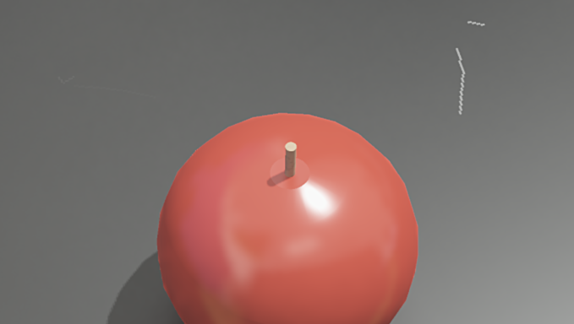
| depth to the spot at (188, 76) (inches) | 17 |
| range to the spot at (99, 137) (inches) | 16 |
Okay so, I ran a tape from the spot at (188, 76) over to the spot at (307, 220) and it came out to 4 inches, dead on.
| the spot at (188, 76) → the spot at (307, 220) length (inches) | 4 |
